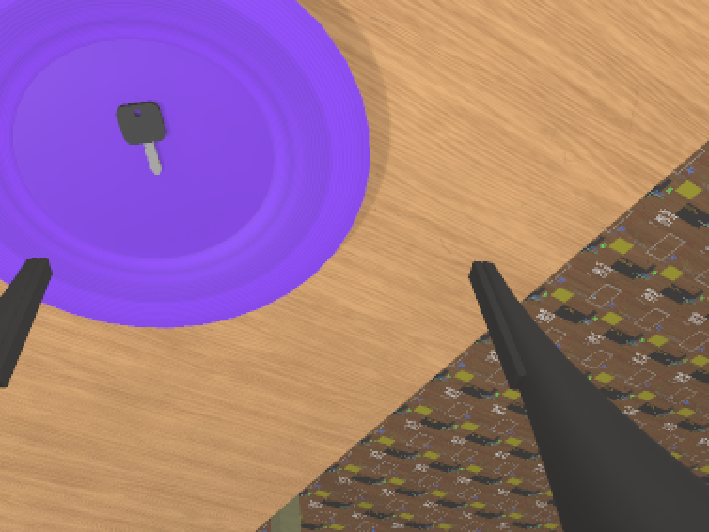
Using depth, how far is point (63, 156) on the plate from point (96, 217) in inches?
Around 1.8 inches.

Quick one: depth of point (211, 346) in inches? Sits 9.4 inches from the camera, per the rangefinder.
9.4 inches.

